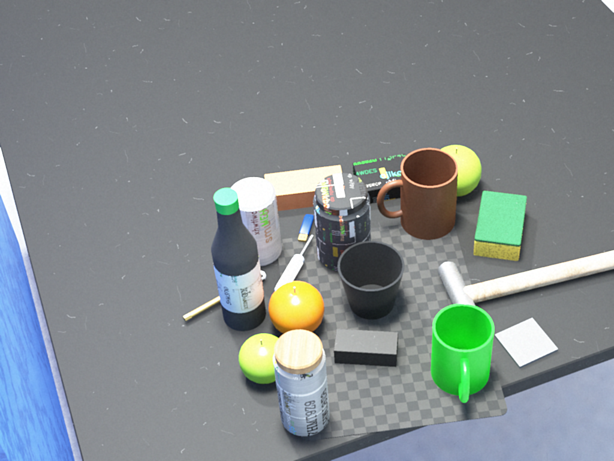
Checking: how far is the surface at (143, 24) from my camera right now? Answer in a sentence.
It's 1.97 meters away.
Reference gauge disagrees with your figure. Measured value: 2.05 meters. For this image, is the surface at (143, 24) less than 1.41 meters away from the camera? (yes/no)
no
